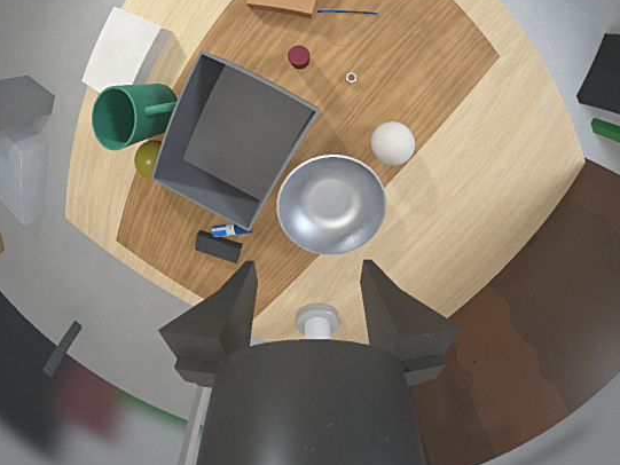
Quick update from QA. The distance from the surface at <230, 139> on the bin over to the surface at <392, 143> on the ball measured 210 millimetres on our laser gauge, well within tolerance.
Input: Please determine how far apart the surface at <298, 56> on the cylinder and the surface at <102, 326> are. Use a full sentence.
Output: The direct distance between the surface at <298, 56> on the cylinder and the surface at <102, 326> works out to 2678 millimetres.
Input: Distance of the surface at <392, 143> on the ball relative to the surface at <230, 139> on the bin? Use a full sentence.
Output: As the crow flies, the surface at <230, 139> on the bin to the surface at <392, 143> on the ball is 210 millimetres.
